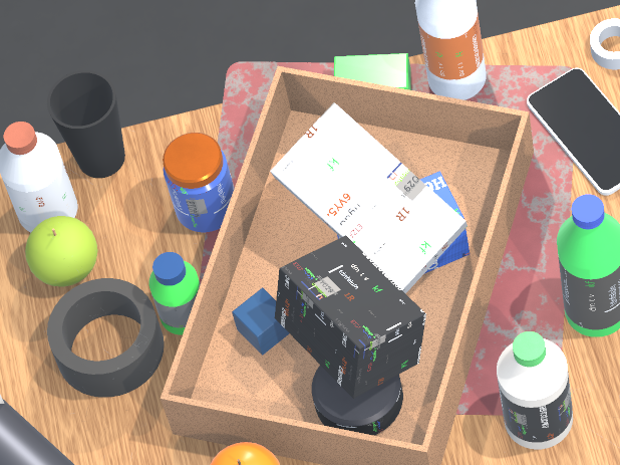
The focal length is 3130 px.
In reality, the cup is 6 cm wide.
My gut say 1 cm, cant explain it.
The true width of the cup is 6 cm.
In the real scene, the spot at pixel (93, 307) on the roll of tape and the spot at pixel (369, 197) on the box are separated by 30 cm, point to point.
